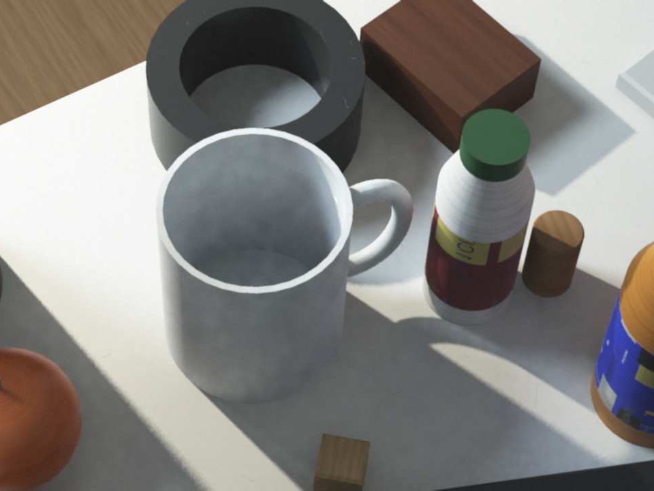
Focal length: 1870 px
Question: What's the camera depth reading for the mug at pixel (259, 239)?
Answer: About 91.5 cm from the camera.

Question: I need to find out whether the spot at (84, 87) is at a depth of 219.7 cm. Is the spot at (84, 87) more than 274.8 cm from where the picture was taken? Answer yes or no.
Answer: no

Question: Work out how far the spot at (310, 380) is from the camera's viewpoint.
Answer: 88.4 cm from the camera.

